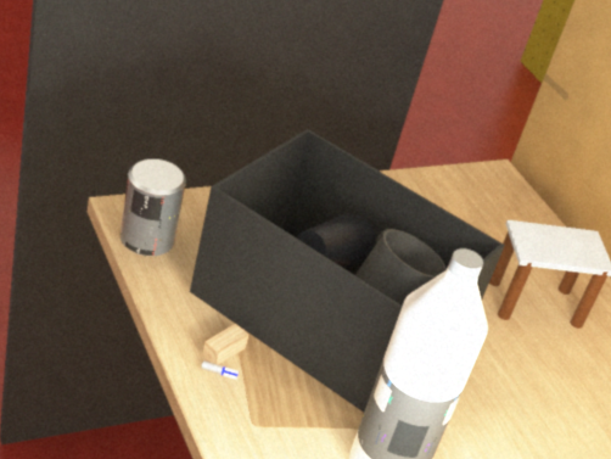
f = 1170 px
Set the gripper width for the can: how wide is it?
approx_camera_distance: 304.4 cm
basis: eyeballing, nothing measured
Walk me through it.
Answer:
Depth ≈ 149.2 cm
Endpoints: (124, 203), (180, 212)
Size in pixels = √((180 - 124)² + (212 - 203)²) = 57 px
Physical size = depth × size in pixels / focal length = 149.2 × 57 / 1170 = 7.3 cm
